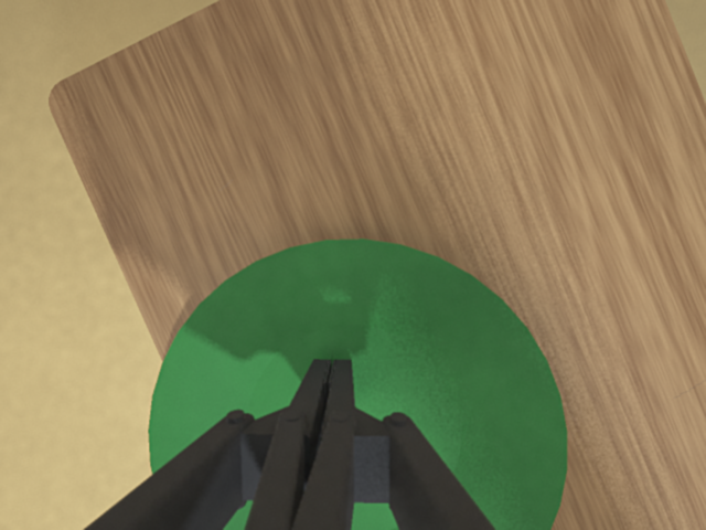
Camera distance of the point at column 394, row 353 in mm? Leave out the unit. 128
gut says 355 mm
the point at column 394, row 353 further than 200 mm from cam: no
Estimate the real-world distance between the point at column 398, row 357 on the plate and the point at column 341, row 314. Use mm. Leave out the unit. 30
